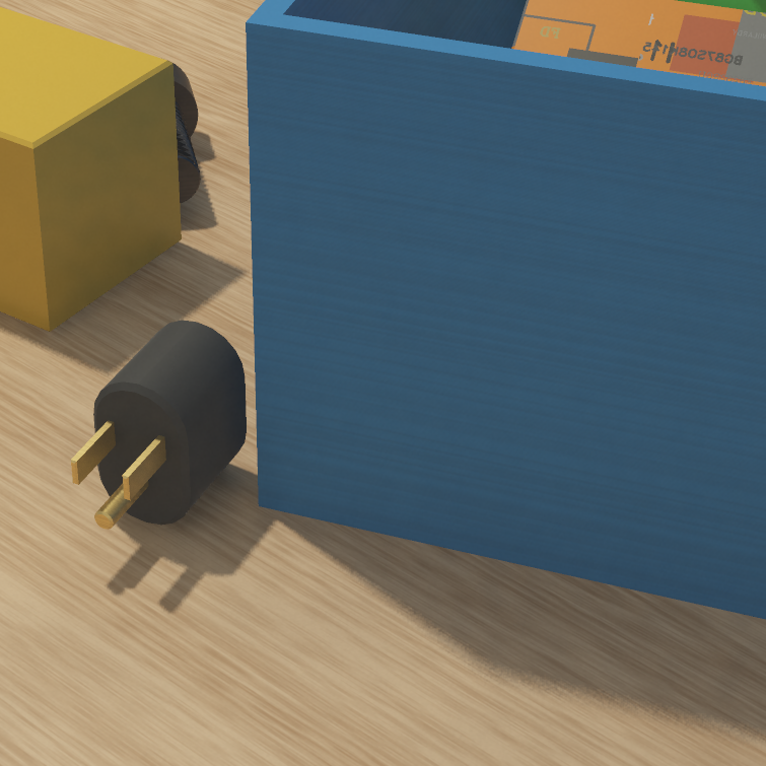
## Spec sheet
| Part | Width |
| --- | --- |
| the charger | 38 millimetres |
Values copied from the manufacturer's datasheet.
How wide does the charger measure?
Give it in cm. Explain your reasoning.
Physical size = 3.8 cm (given)
So the width is 3.8 cm.
